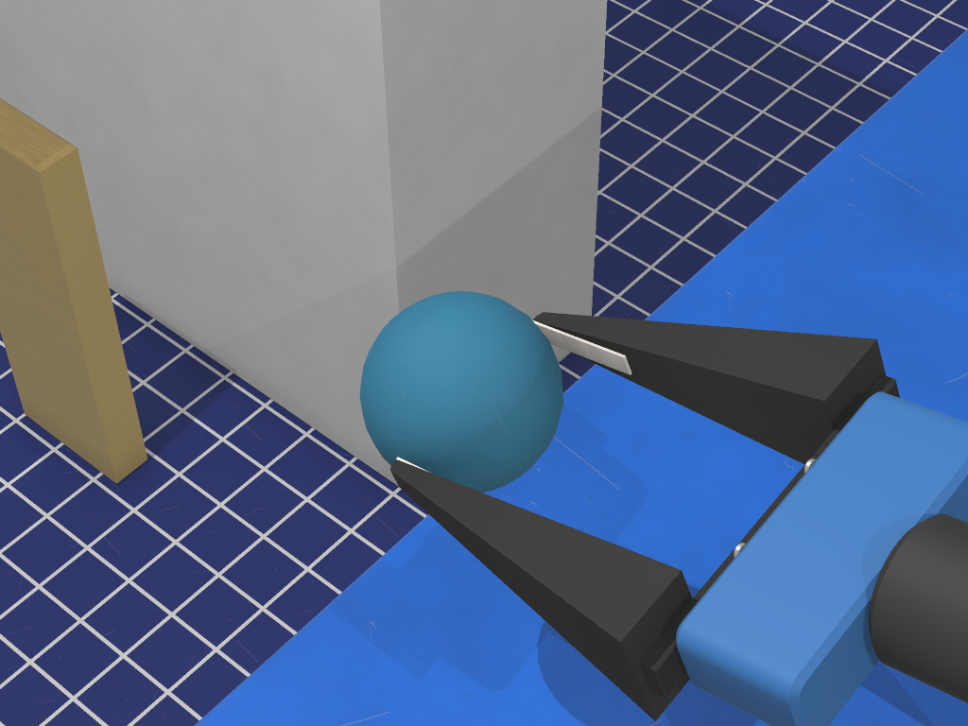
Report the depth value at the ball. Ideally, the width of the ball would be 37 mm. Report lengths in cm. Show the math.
Actual size ≈ 6.5 cm
Opposite edges: (366, 358), (559, 415)
Apparent size = √((559 - 366)² + (415 - 358)²) = 201 px
Focal length ≈ 1820 px
Distance = focal length × actual size / apparent size = 1820 × 6.5 / 201 = 58.9 cm
